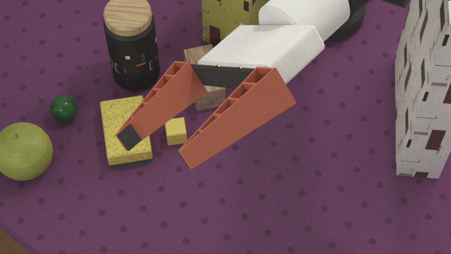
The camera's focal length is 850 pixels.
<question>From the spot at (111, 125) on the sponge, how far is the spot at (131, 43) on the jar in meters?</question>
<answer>Approx. 0.111 m.</answer>
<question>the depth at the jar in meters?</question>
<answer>Approx. 1.064 m.</answer>
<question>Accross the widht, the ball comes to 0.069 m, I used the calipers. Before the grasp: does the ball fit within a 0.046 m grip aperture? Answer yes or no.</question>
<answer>No.</answer>
